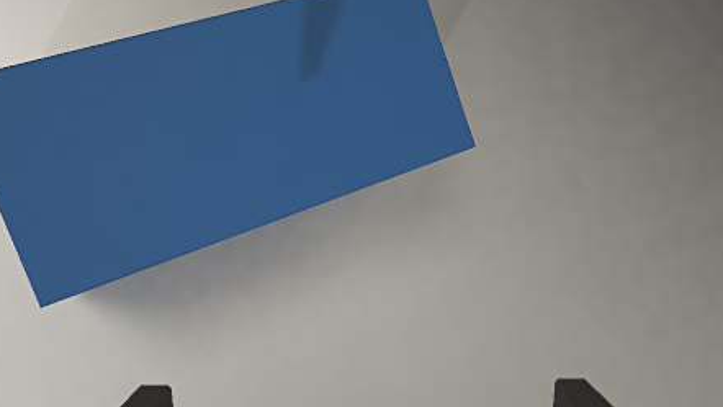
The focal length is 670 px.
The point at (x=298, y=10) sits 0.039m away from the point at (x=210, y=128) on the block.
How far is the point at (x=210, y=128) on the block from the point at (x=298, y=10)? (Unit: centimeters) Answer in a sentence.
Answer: As the crow flies, the point at (x=210, y=128) on the block to the point at (x=298, y=10) is 3.9 cm.
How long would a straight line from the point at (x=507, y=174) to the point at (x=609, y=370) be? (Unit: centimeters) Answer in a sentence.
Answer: Between the point at (x=507, y=174) and the point at (x=609, y=370), the distance is 10.3 cm.
